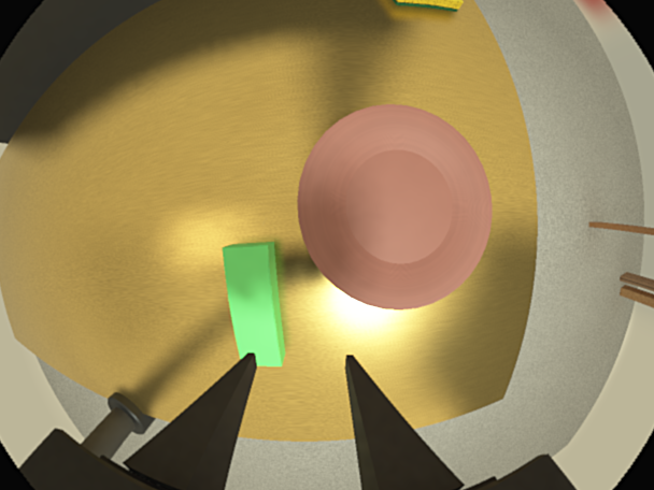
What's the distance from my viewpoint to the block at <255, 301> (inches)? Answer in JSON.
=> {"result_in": 7.1}
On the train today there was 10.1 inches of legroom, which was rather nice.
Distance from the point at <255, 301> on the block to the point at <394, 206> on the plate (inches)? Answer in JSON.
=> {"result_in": 5.5}
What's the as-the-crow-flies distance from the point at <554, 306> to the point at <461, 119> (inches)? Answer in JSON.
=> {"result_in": 69.3}
